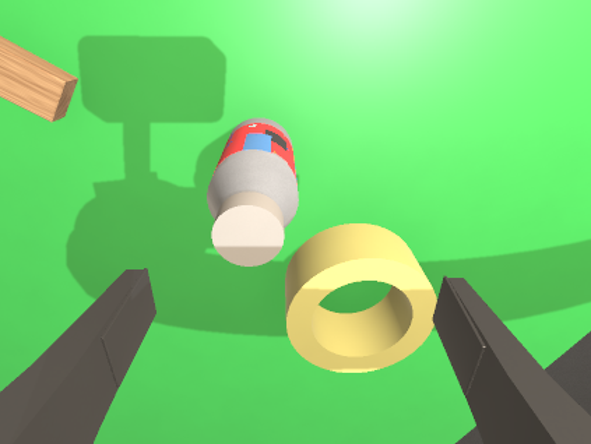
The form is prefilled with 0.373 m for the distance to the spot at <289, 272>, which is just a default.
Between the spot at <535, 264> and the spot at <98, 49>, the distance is 0.372 m.
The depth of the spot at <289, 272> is 0.288 m.
